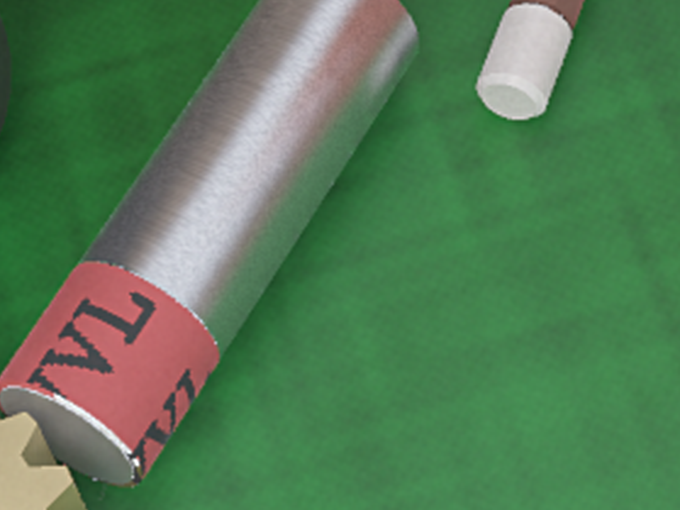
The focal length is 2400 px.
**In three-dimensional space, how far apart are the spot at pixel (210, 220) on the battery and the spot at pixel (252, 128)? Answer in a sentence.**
The Euclidean distance from the spot at pixel (210, 220) on the battery to the spot at pixel (252, 128) measures 0.014 metres.

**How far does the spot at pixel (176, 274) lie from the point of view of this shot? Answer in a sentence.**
Seen from the camera, the spot at pixel (176, 274) lies at a depth of 0.285 metres.

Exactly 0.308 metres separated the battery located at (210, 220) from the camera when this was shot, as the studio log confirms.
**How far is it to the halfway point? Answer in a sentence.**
It works out to 0.154 metres.

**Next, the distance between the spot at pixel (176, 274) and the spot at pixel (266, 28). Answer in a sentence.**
A straight line from the spot at pixel (176, 274) to the spot at pixel (266, 28) would be 0.039 metres long.

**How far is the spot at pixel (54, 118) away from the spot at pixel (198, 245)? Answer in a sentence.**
The straight-line distance between the spot at pixel (54, 118) and the spot at pixel (198, 245) is 0.051 metres.

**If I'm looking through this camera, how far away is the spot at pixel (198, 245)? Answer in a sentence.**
Measured from the camera, the spot at pixel (198, 245) is 0.306 metres away.

